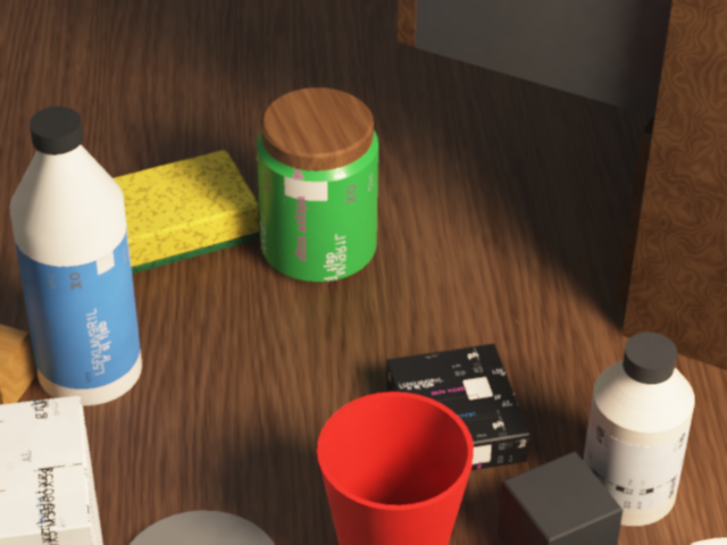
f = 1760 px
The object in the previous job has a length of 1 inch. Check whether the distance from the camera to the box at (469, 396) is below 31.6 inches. No.
